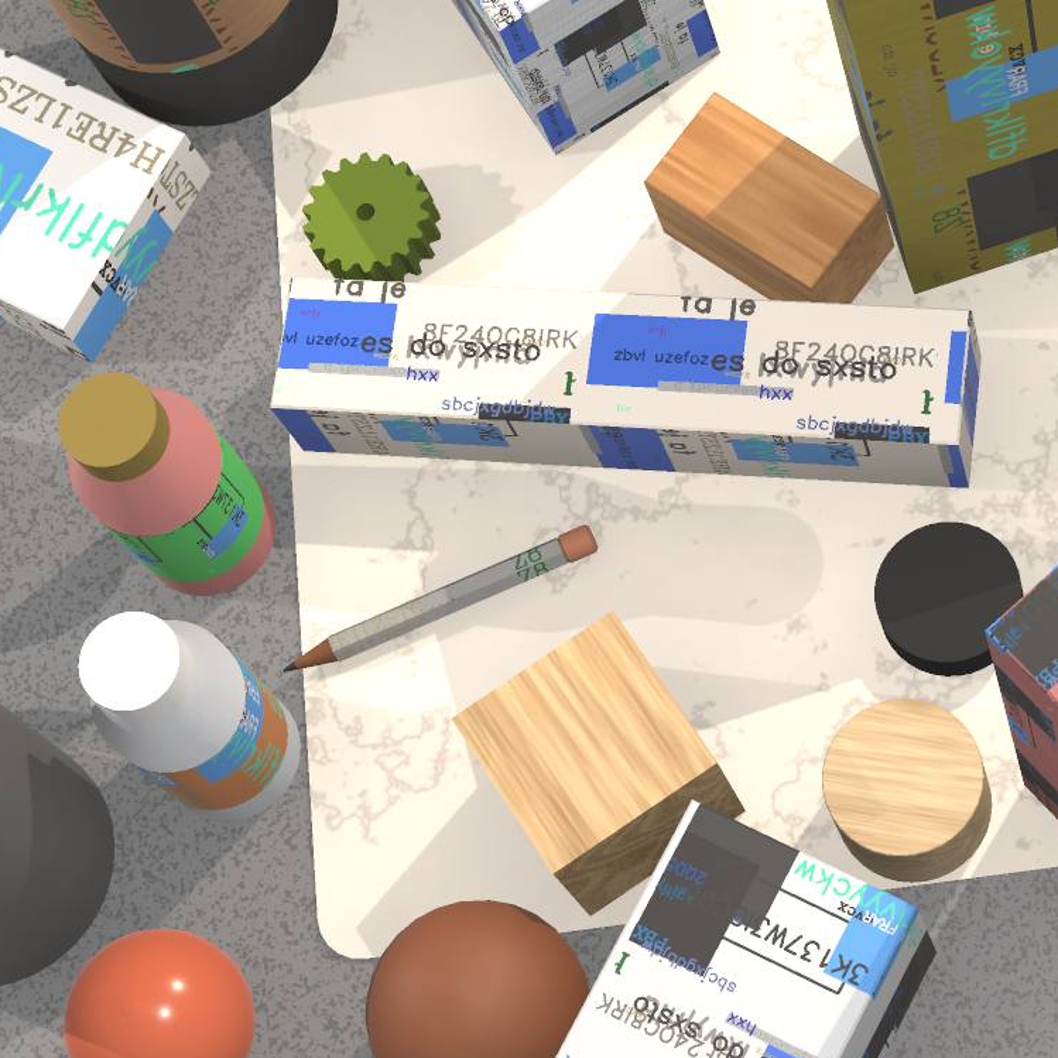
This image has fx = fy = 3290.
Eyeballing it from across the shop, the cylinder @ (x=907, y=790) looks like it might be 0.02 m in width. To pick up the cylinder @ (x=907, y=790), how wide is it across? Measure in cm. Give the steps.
Depth ≈ 97.8 cm
Endpoints: (836, 826), (979, 755)
Size in pixels = sqrt((979 - 836)^2 + (826 - 755)^2) = 160 px
Physical size = depth * size in pixels / focal length = 97.8 * 160 / 3290 = 4.8 cm
